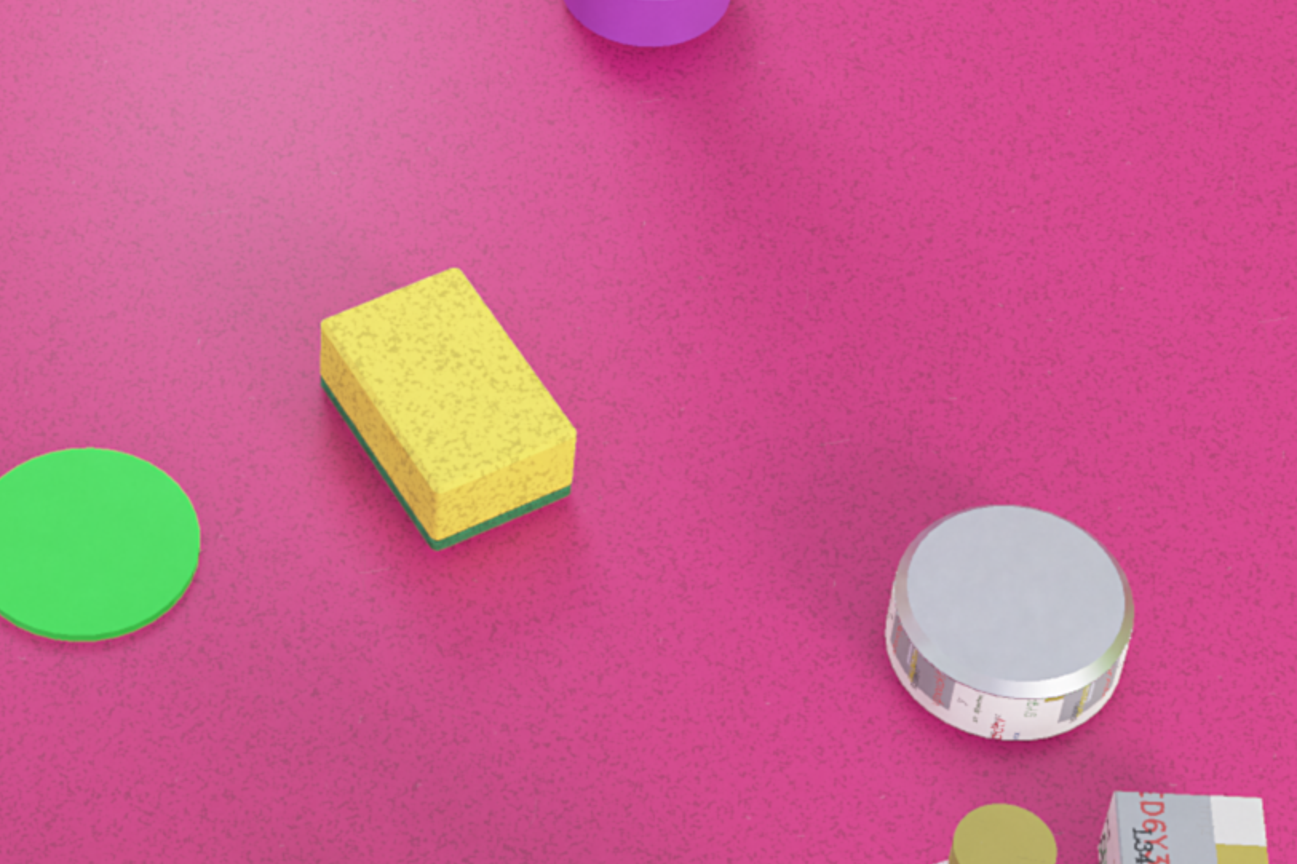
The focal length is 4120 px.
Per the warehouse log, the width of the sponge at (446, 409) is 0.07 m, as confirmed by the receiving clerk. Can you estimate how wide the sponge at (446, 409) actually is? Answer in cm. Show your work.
Real size: about 7.0 cm (your figure)
So the width is 7.0 cm.
